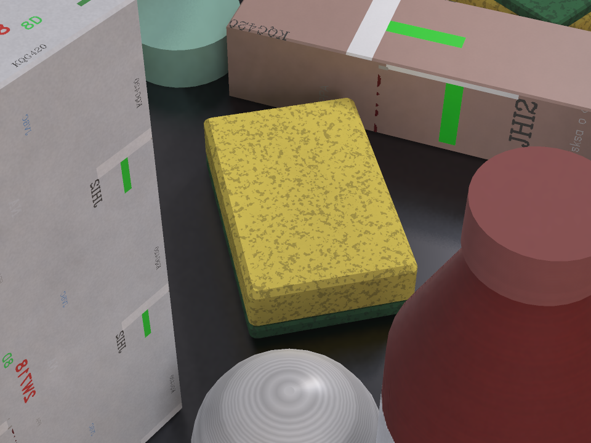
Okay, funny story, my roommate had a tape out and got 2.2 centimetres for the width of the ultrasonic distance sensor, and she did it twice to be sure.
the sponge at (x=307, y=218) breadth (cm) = 6
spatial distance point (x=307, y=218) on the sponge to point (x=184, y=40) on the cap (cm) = 11.3
